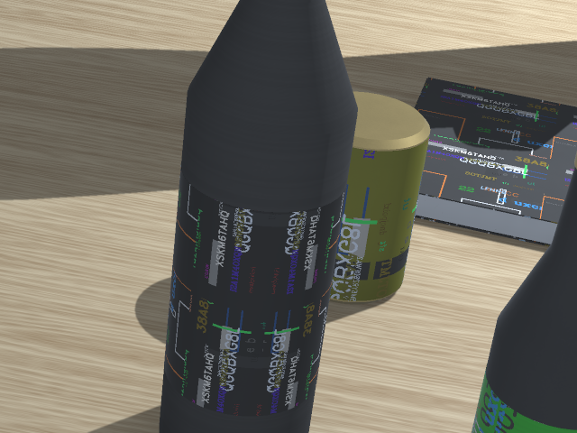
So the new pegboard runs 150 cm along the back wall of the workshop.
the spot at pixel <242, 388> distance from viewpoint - 61.5 cm
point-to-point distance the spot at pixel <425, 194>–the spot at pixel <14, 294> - 28.7 cm
